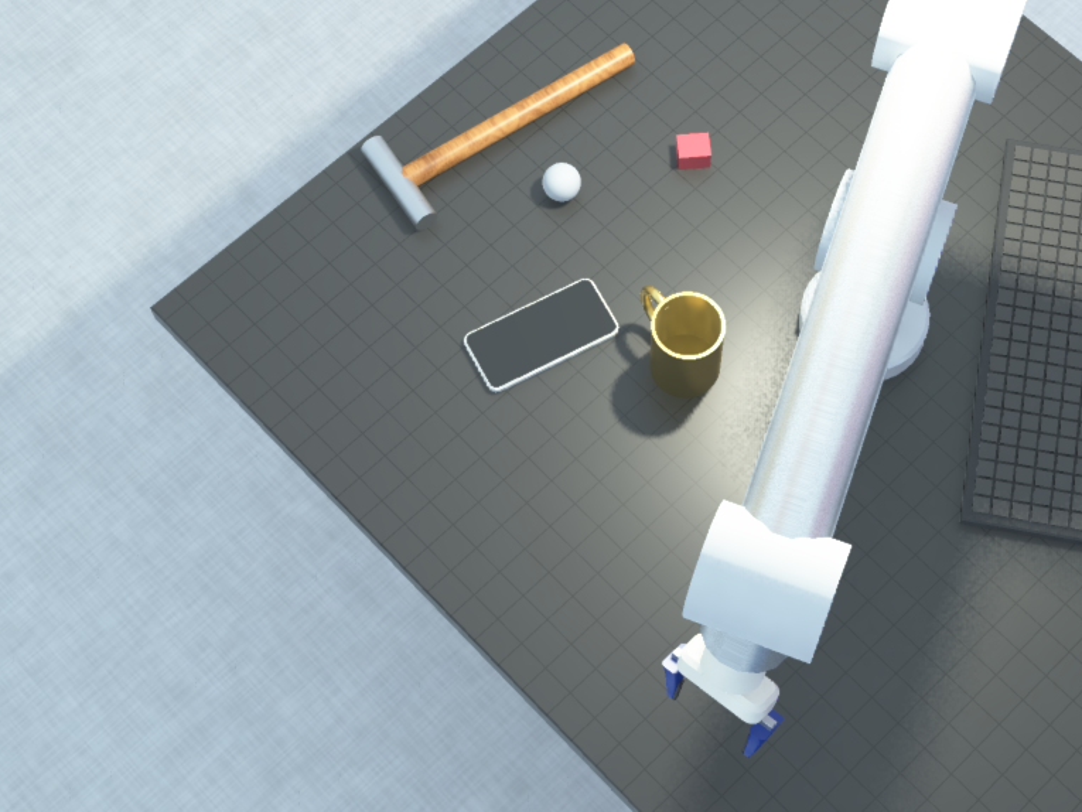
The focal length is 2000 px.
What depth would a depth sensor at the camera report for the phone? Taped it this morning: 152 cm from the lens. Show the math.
Depth ≈ 152.0 cm (given)
So the depth is 152.0 cm.
